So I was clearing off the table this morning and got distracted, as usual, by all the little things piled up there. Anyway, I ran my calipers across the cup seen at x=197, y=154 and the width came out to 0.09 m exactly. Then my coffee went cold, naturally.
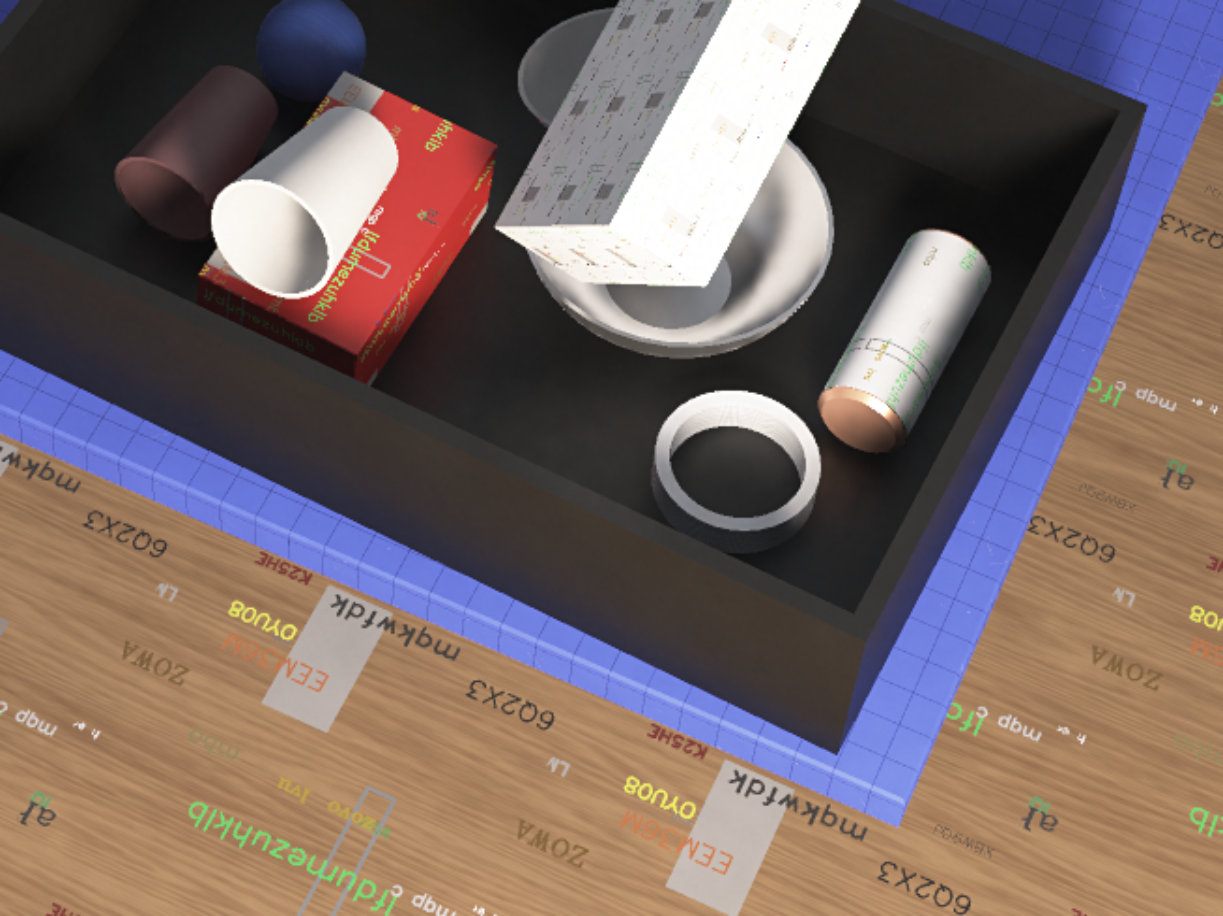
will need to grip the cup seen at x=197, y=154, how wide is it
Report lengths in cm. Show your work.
True span = 9.0 cm, as given
So the width is 9.0 cm.
